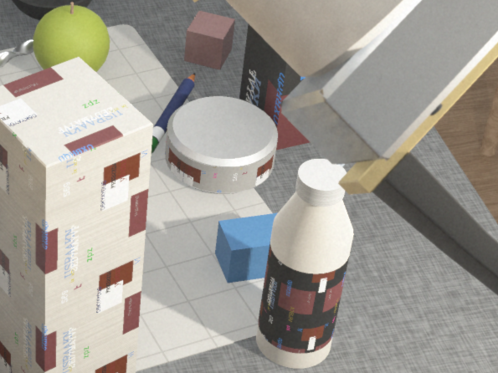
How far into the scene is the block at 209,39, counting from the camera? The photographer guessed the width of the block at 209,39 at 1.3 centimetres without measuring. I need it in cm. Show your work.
Actual span ≈ 3.9 cm
Opposite edges: (186, 34), (231, 45)
Span in the image = √((231 - 186)² + (45 - 34)²) = 46 px
Focal length ≈ 1400 px
Distance = focal length × actual span / span in the image = 1400 × 3.9 / 46 = 118.7 cm
